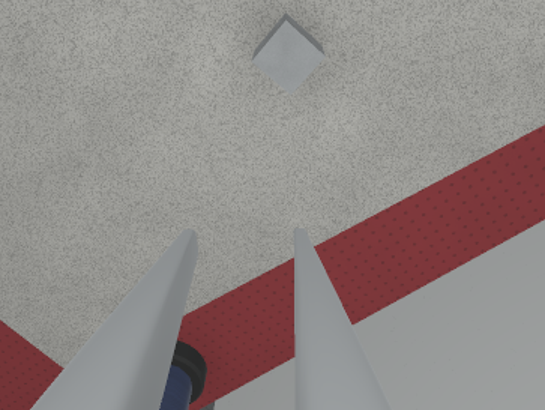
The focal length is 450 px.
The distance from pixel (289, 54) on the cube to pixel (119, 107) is 14.4 cm.
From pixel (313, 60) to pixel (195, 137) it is 11.9 cm.
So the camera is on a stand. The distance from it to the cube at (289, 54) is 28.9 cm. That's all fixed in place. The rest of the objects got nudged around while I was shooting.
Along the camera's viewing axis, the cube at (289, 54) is 28.9 cm out.
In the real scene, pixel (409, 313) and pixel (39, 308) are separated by 55.6 cm, point to point.
